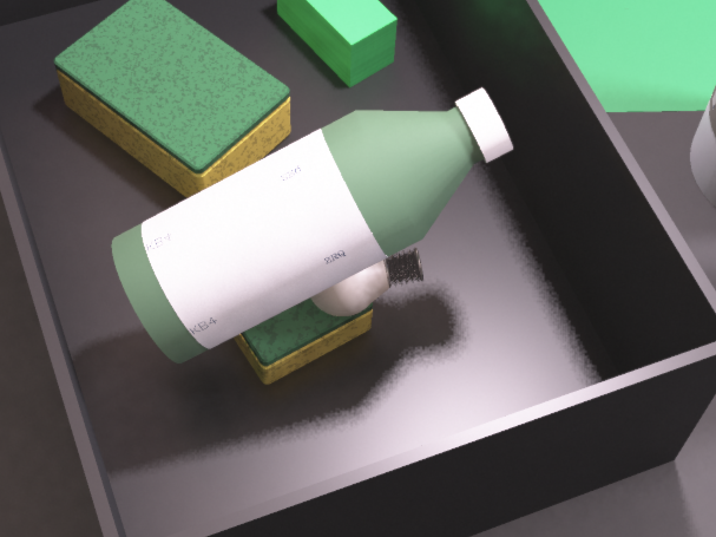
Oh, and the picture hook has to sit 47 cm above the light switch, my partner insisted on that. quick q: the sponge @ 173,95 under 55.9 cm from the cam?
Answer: no
